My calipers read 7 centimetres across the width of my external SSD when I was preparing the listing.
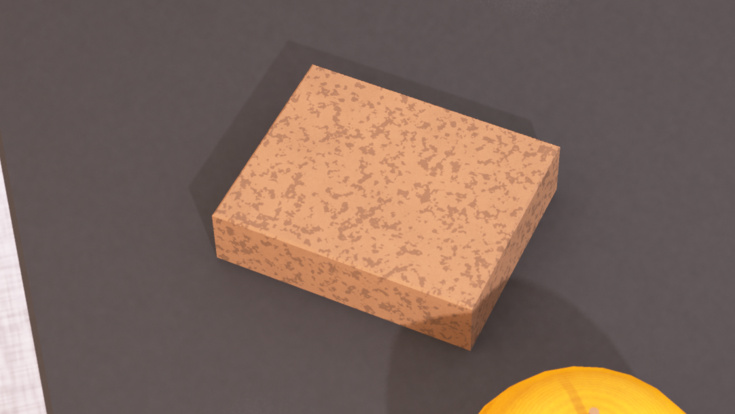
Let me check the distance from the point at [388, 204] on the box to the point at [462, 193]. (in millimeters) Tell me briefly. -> I get 23 mm.
